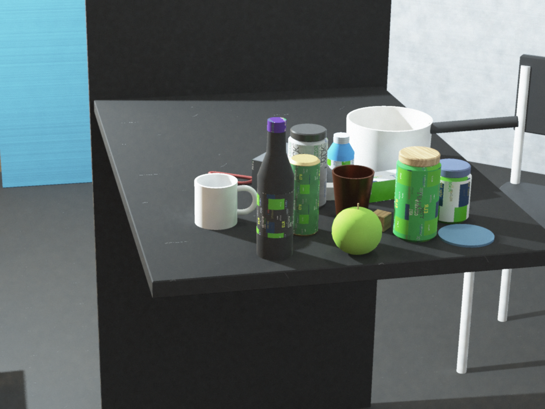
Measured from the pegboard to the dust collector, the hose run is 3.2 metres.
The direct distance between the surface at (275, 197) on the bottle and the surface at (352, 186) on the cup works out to 0.2 metres.
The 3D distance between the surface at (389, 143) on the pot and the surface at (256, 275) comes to 0.5 metres.
